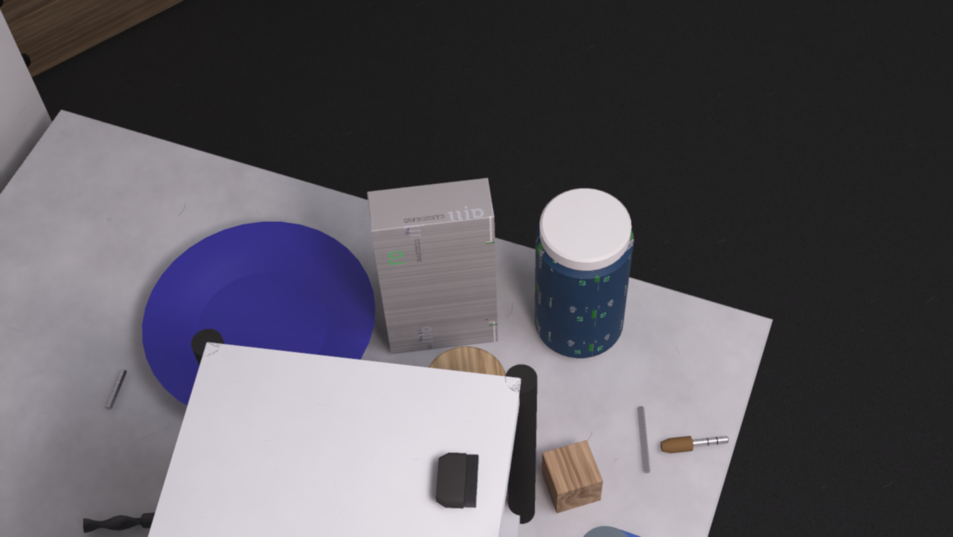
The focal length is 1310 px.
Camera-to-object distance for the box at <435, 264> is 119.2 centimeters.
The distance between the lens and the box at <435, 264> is 119.2 centimeters.
